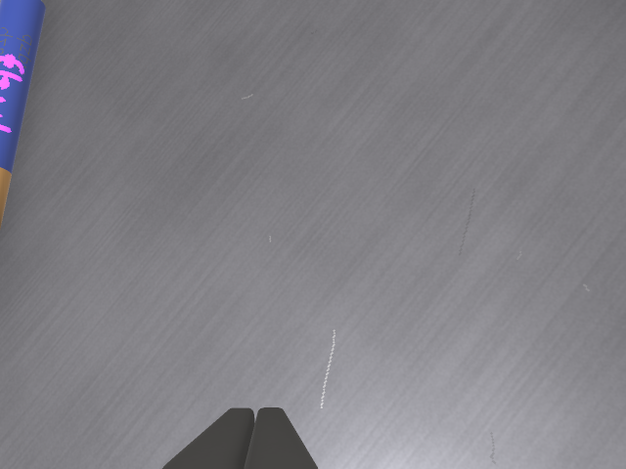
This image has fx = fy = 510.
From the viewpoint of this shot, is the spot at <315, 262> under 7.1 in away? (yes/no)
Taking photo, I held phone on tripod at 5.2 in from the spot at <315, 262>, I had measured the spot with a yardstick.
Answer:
yes
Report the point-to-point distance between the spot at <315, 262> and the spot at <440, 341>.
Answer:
1.4 in
